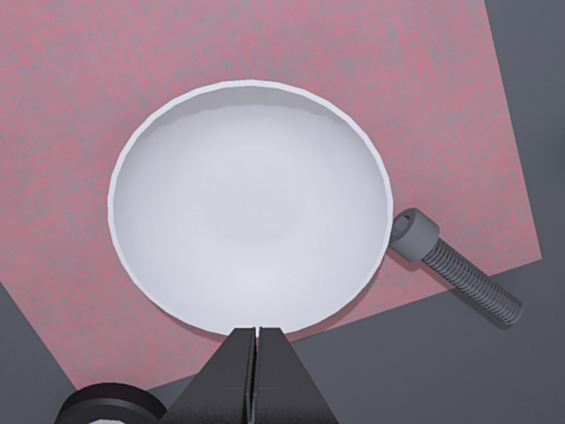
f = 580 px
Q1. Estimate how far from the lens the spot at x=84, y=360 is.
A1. 438 mm.

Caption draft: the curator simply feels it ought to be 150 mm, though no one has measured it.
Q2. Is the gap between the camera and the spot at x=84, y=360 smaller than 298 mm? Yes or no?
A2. No.

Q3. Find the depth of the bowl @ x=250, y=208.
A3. 383 mm.

